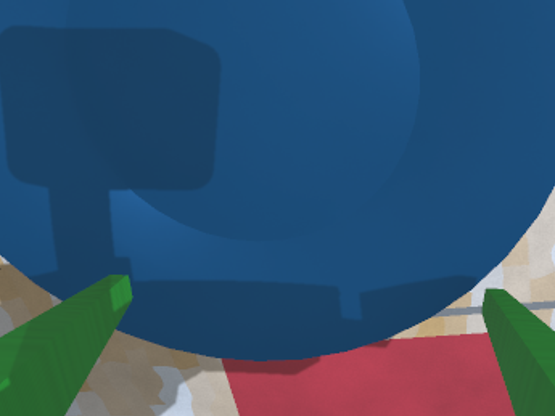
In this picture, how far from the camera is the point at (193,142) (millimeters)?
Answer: 132
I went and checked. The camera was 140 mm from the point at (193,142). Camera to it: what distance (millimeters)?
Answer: 140
